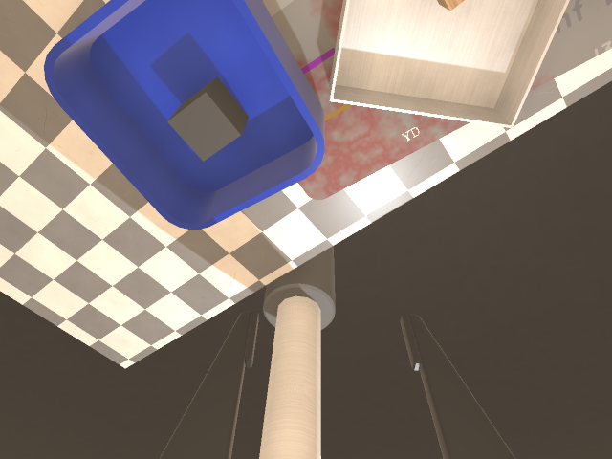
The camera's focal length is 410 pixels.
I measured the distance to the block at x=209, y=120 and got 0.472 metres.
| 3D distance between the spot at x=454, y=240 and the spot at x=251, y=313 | 1.762 metres |
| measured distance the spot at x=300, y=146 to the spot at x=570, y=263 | 1.808 metres |
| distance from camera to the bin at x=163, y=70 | 0.501 metres |
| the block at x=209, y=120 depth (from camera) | 0.472 metres |
